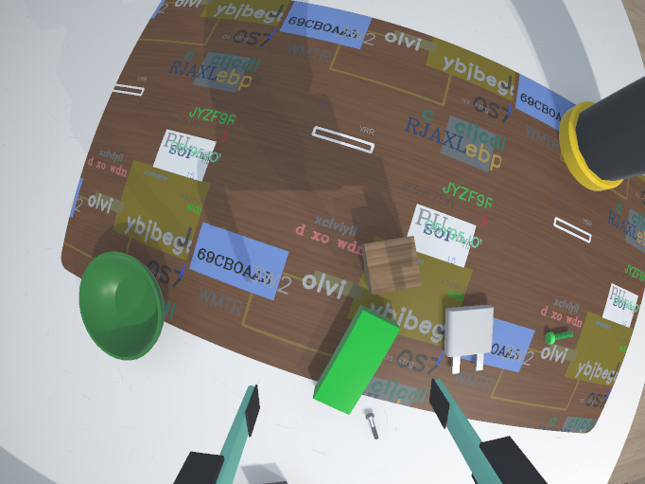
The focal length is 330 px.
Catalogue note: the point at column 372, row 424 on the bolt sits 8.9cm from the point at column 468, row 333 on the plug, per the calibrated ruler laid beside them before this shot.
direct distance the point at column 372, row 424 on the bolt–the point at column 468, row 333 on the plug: 8.9cm
